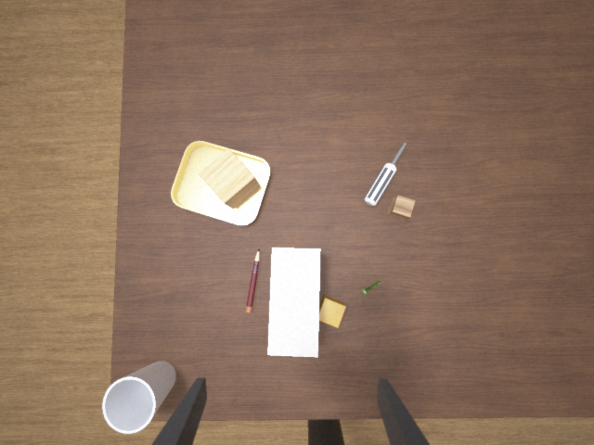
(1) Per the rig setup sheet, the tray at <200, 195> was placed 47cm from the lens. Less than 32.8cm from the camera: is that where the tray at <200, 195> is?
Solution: No.
